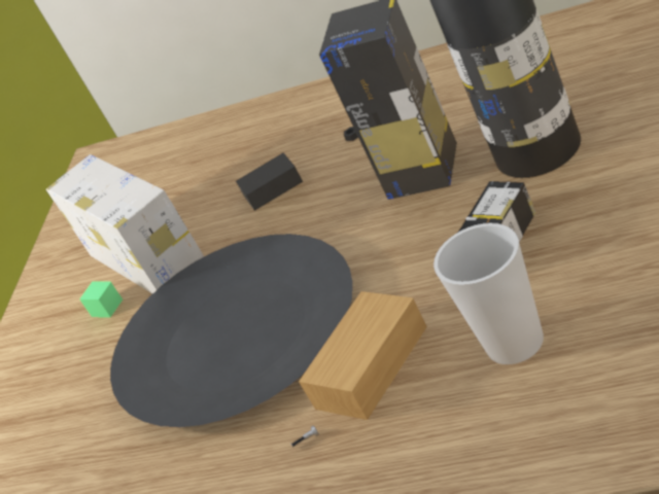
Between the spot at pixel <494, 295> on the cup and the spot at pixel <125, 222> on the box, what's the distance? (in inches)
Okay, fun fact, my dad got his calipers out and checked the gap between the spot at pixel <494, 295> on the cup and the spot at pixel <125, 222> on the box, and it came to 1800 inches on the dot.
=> That 1800 inches doesn't fit this picture. I'd estimate 17.2 inches.
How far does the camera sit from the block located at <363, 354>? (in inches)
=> About 43.8 inches
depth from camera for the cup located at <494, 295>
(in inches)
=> About 40.6 inches
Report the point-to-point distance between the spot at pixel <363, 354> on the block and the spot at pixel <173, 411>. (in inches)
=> About 7.8 inches
